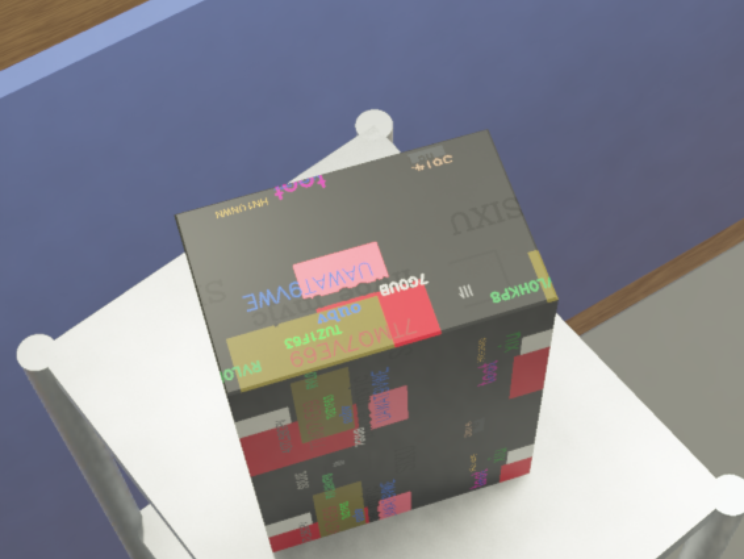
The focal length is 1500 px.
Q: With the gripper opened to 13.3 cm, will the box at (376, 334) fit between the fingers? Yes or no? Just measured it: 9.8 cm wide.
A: yes
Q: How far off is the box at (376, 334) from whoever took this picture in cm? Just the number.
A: 42.6
